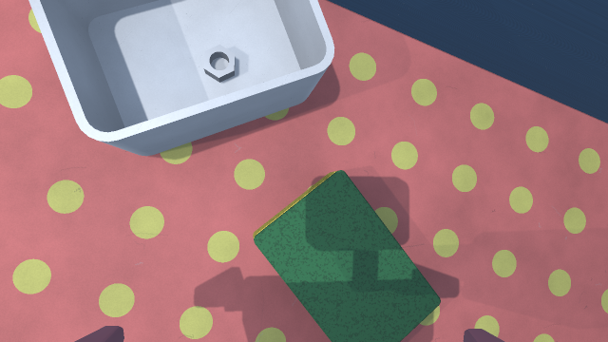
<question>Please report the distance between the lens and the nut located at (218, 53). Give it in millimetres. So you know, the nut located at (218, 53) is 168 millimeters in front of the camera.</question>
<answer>Depth: 168 millimeters.</answer>
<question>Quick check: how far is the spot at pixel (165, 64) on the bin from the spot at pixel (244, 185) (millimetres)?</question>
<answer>70 millimeters</answer>
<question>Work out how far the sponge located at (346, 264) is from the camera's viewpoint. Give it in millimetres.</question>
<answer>Depth: 159 millimeters.</answer>
